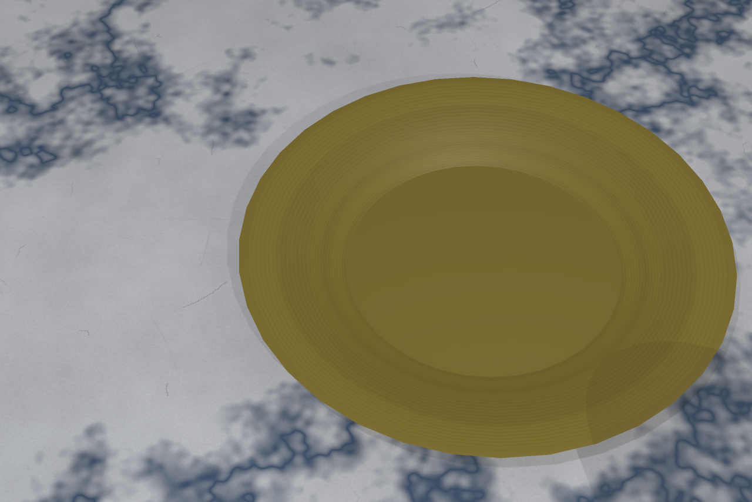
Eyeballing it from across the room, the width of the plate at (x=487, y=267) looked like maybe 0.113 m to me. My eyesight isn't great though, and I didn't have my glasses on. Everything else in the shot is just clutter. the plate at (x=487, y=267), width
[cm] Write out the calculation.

Depth: about 40.0 cm
Opposite edges: (239, 246), (735, 287)
Apparent size = sqrt((735 - 239)^2 + (287 - 246)^2) = 498 px
Focal length: about 1140 px
Actual size = depth * apparent size / focal length = 40.0 * 498 / 1140 = 17.5 cm
